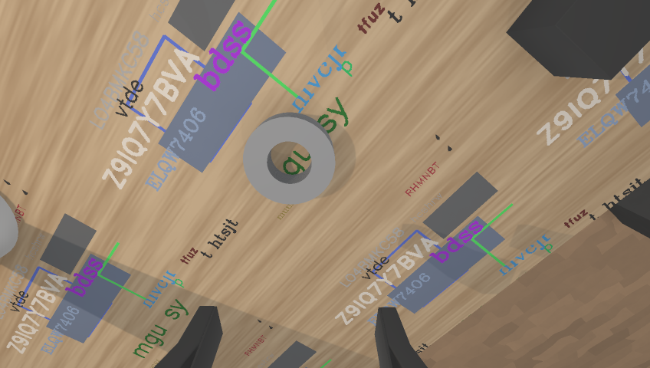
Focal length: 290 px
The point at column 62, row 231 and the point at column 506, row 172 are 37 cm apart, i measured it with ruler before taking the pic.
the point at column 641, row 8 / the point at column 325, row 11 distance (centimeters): 16.9
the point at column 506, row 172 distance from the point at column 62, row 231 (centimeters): 37
